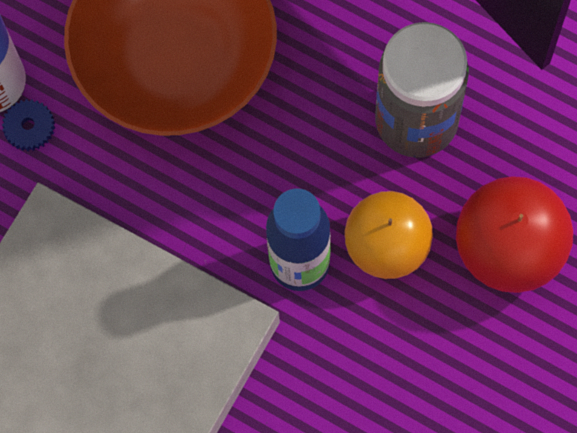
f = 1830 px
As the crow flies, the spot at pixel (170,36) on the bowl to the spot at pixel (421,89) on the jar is 23 centimetres.
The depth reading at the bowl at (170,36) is 135 centimetres.
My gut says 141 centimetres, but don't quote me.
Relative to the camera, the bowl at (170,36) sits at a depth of 135 centimetres.
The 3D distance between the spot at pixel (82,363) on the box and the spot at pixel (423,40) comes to 32 centimetres.
